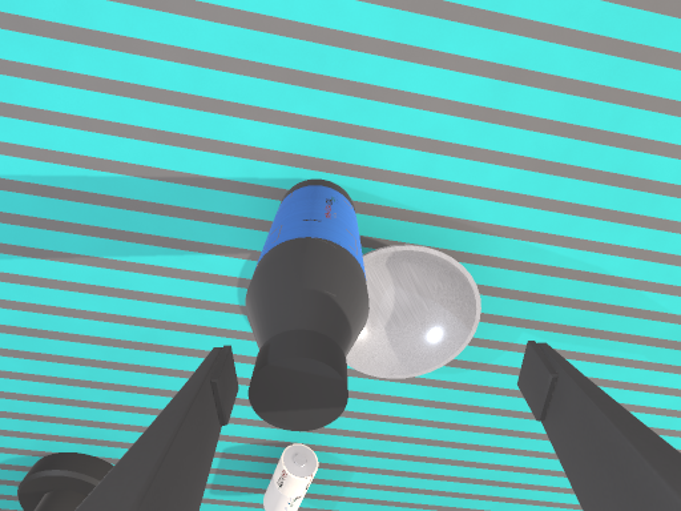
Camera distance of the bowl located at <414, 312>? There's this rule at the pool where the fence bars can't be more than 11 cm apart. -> Around 28.5 cm.
